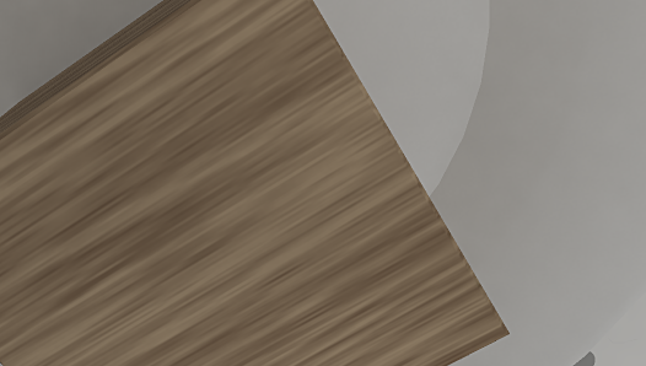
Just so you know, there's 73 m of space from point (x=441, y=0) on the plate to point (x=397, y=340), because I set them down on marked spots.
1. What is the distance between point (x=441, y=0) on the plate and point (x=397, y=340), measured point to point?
I think there's been a mix-up: it looks like 73 millimetres, not 73 m.
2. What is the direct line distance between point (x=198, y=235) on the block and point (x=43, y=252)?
approximately 19 millimetres
